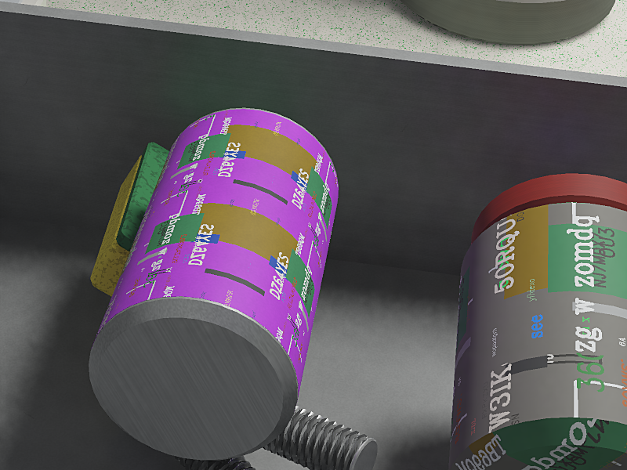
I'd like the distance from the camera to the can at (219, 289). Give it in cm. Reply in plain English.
I'd say 42.6cm.
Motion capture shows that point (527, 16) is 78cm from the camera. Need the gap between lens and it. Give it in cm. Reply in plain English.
The camera is 78cm from point (527, 16).
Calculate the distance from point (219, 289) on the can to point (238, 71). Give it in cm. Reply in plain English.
It comes to 18.3cm.
